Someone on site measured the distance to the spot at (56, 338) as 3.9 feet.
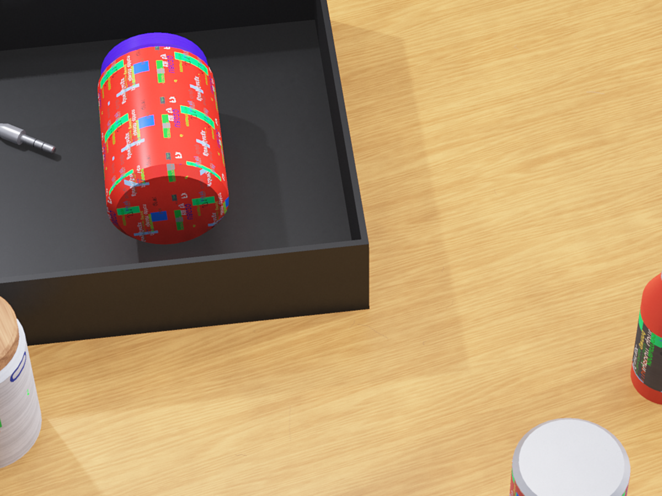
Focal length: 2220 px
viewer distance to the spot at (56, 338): 3.9 feet
